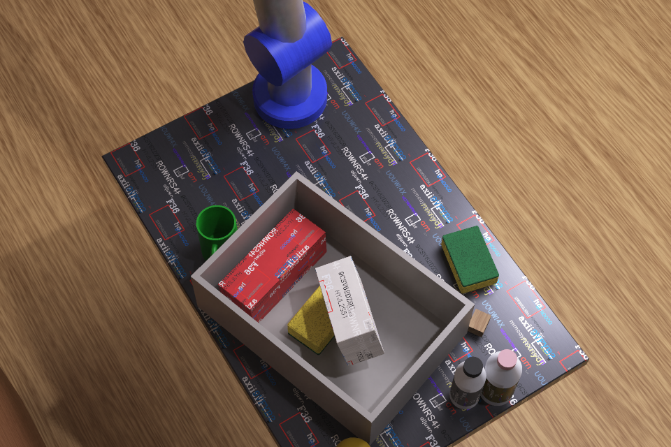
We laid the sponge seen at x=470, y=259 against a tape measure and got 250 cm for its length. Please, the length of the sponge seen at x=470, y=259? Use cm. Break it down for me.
250 cm can't be right, so I'll go by the picture.
Distance from the camera ≈ 204.8 cm
Endpoints: (458, 231), (481, 287)
Span in pixels = √((481 - 458)² + (287 - 231)²) = 61 px
Focal length ≈ 1190 px
Actual span = distance from the camera × span in pixels / focal length = 204.8 × 61 / 1190 = 10.5 cm
